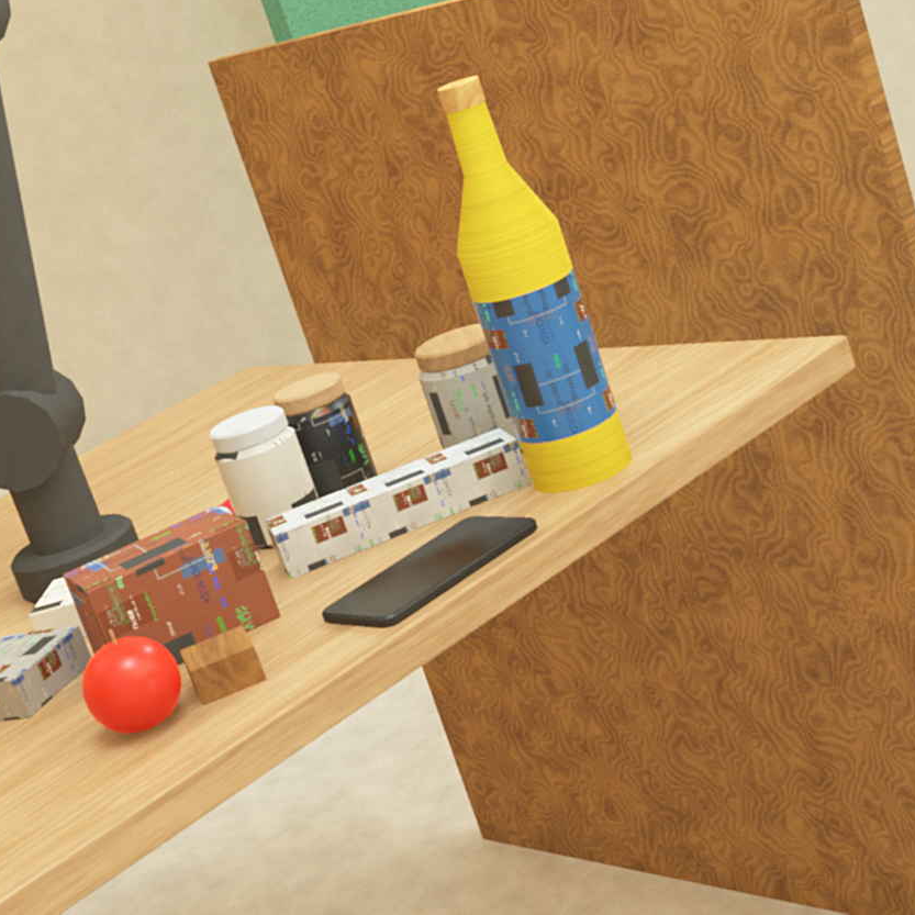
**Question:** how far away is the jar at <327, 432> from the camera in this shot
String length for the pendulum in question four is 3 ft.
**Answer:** ~5.5 ft

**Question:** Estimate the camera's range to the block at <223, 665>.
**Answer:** ~4.5 ft

